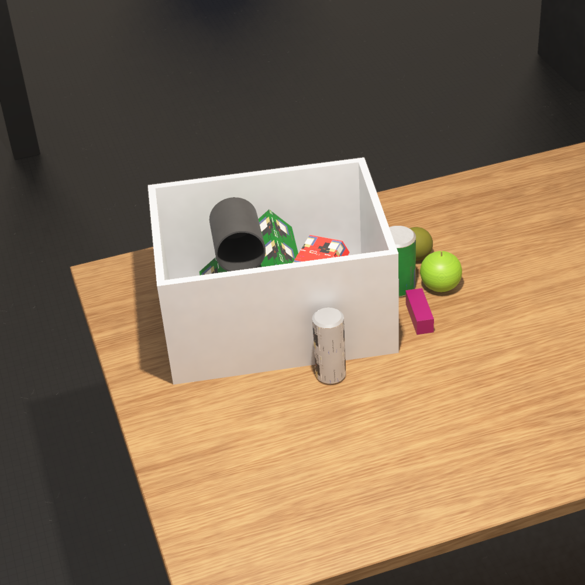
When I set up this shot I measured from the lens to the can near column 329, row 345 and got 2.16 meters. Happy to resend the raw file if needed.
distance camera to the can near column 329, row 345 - 2.16 meters.
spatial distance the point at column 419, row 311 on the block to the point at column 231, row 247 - 0.38 meters.
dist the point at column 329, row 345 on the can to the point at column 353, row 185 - 0.4 meters.
